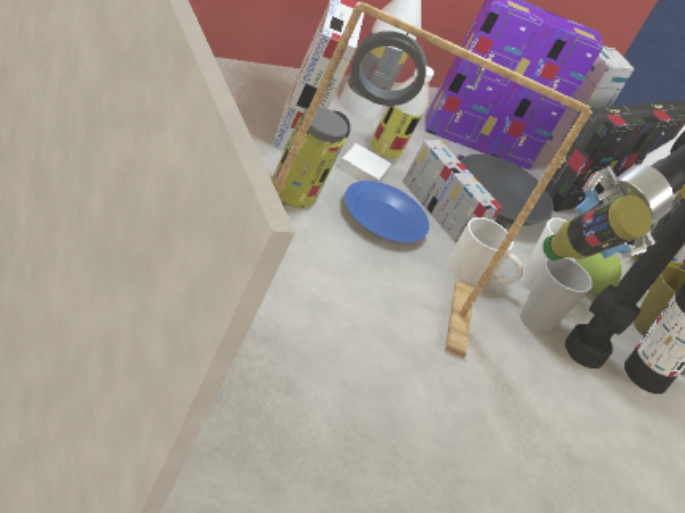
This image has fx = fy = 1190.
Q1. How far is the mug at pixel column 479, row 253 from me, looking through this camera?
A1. 71 in

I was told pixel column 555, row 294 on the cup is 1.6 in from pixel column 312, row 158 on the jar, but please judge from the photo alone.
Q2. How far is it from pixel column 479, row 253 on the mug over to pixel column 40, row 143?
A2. 27.1 in

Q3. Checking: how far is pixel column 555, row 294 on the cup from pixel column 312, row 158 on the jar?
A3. 16.3 in

